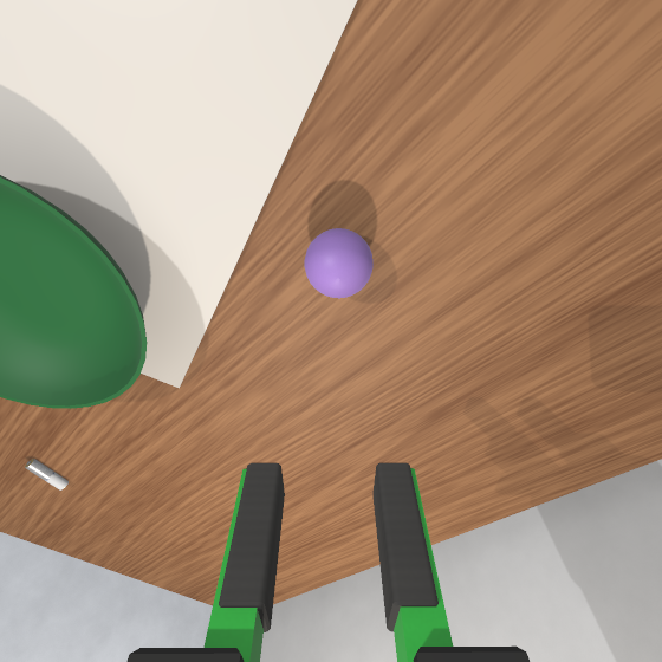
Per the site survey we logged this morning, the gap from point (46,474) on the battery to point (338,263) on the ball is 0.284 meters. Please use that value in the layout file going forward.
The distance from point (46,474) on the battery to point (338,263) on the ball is 0.284 meters.
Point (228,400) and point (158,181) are 0.129 meters apart.
